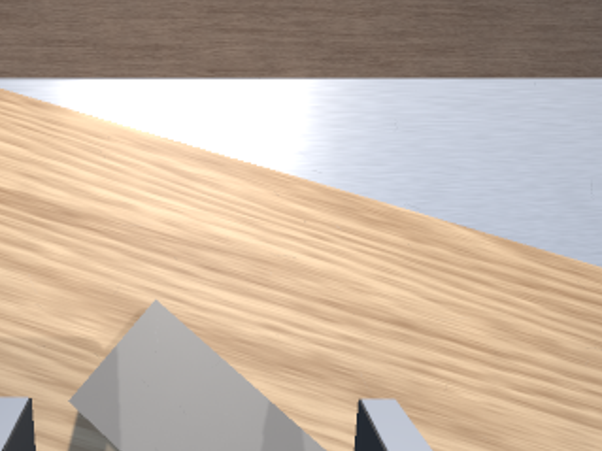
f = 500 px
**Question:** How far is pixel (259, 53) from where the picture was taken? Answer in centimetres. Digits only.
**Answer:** 98.3

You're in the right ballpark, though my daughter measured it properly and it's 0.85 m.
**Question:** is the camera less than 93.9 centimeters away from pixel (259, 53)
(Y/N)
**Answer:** Y

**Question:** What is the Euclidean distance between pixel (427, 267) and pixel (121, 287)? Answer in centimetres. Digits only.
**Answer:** 13.3

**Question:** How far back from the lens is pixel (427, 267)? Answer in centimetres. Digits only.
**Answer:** 23.9

